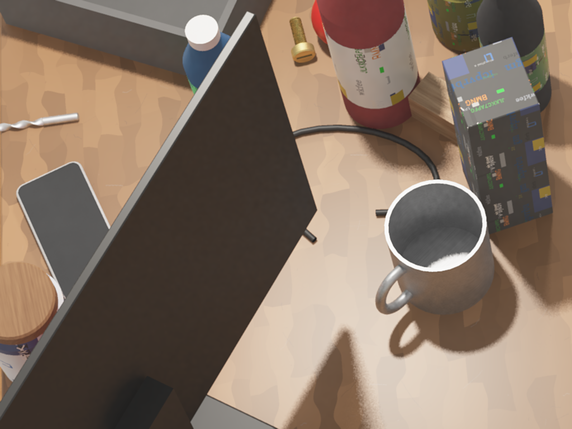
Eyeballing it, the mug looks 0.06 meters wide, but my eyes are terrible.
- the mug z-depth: 2.27 meters
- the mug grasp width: 0.09 meters
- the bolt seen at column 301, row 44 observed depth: 2.37 meters
